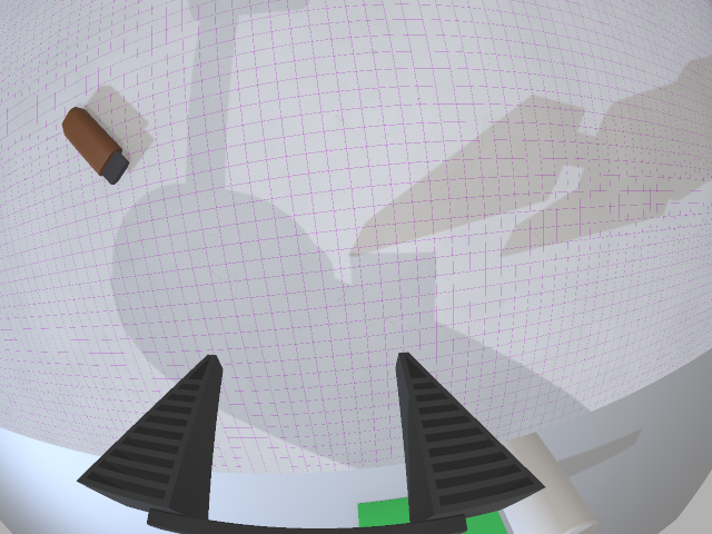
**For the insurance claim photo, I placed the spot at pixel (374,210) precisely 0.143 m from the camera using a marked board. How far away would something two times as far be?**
0.286 m

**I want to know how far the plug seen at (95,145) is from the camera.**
Approximately 0.115 m

